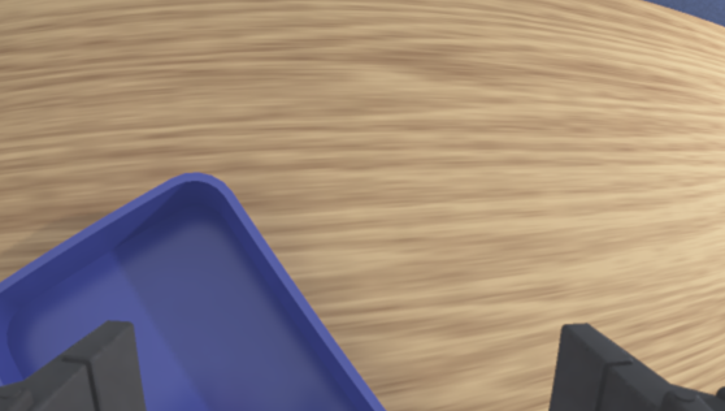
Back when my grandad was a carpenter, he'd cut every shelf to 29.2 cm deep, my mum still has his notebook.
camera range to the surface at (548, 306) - 34.2 cm
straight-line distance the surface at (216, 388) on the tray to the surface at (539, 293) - 22.8 cm
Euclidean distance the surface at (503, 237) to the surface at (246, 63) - 22.5 cm
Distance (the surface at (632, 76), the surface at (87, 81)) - 50.4 cm
